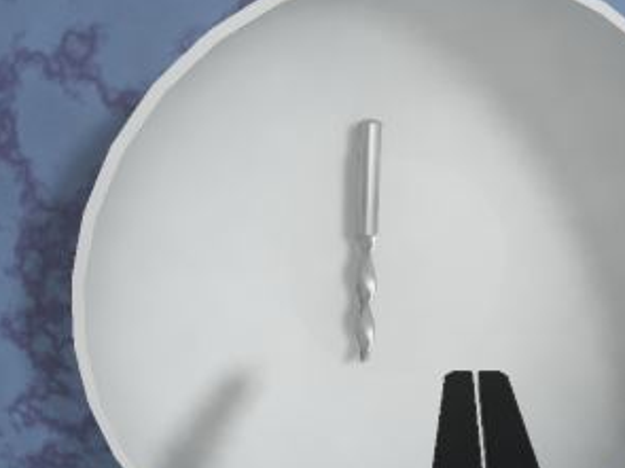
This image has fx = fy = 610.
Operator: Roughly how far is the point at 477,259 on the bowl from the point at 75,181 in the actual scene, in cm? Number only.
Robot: 13.2
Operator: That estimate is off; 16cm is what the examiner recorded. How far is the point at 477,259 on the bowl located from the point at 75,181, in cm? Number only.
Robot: 16
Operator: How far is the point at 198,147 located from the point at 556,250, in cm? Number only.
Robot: 14.7
